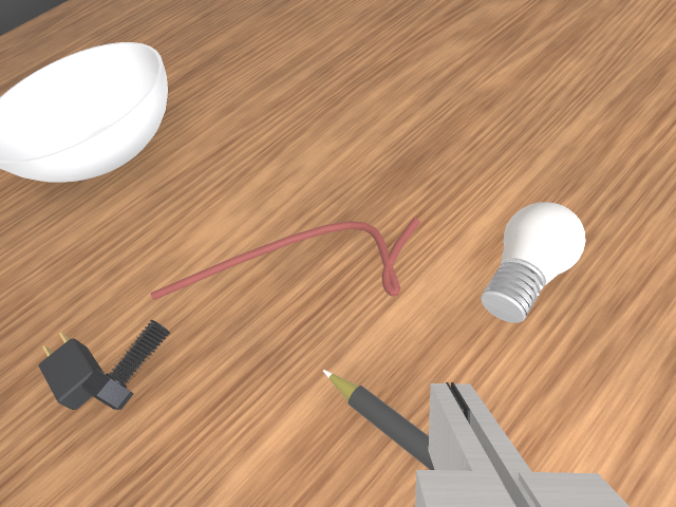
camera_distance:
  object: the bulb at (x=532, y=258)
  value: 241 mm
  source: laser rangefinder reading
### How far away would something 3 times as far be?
723 mm.

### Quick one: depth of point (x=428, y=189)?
334 mm.

